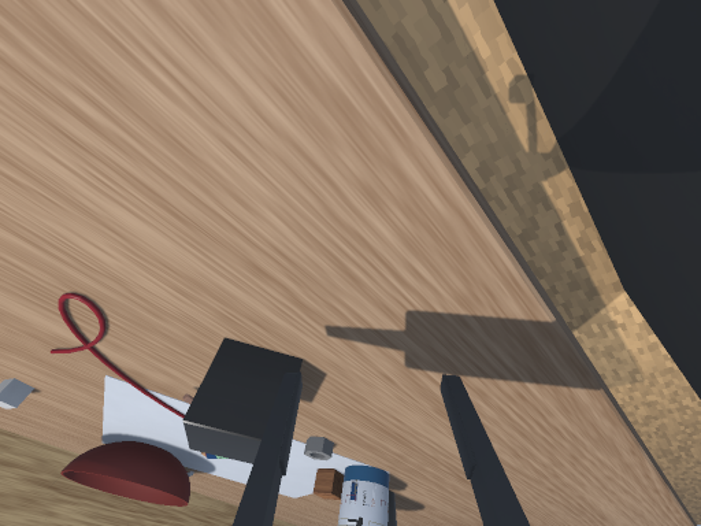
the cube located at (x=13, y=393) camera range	31.7 centimeters
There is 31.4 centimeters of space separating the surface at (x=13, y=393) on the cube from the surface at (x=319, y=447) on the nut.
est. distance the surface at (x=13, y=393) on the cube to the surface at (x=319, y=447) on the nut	31.4 centimeters
